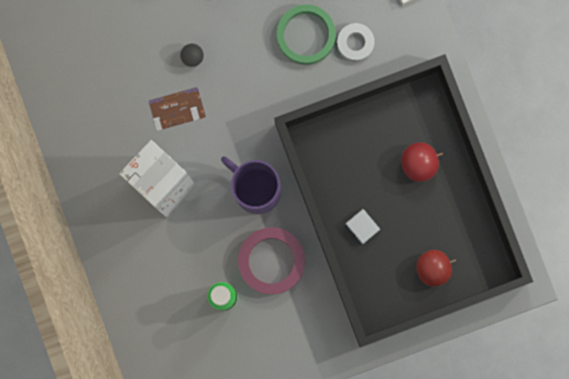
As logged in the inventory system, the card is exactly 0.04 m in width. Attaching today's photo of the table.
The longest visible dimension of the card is 0.07 m.
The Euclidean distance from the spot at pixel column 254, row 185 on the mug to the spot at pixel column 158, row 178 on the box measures 0.19 m.
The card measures 0.04 m across.
